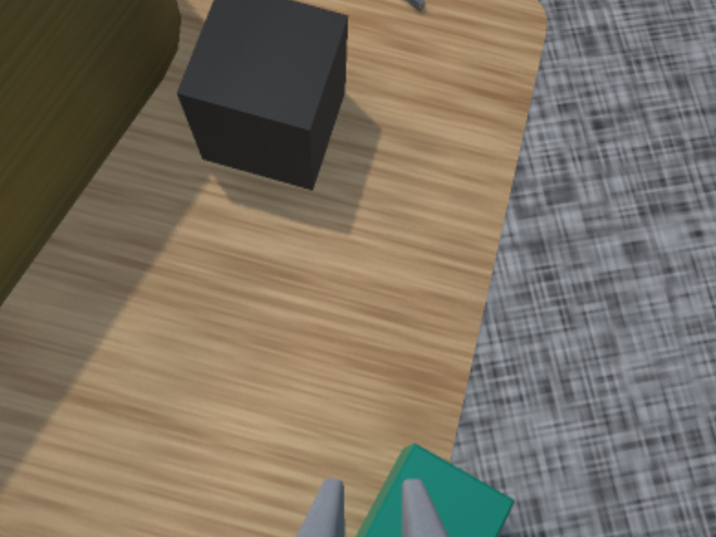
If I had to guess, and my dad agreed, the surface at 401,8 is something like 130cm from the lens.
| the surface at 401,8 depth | 24cm |
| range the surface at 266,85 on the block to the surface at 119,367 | 9cm |
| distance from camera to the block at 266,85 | 19cm |
